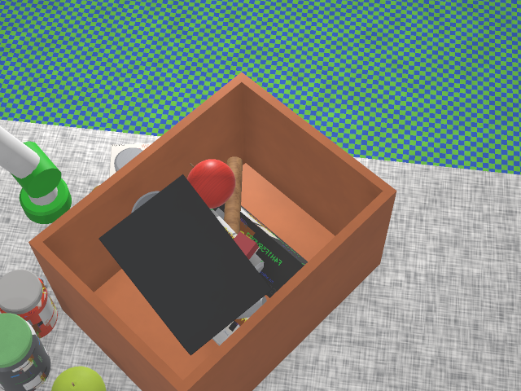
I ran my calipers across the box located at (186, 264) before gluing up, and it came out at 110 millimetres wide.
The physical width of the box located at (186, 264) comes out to 110 millimetres.
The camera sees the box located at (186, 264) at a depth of 921 millimetres.
